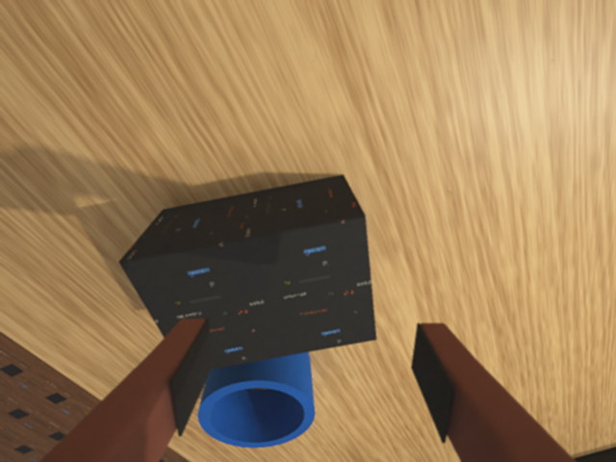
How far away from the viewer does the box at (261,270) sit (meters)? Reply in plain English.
Roughly 0.153 m from the viewpoint.
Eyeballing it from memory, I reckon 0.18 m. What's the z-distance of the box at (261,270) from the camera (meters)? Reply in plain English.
Maybe 0.153 m.
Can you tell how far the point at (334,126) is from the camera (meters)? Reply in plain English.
Around 0.182 m.
